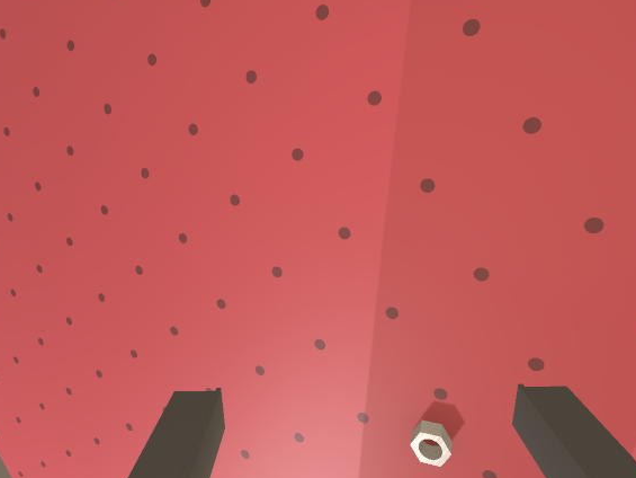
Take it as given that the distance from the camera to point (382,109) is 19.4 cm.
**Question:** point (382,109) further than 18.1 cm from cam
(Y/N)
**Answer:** Y

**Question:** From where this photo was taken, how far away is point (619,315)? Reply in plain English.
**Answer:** Depth: 17.7 cm.

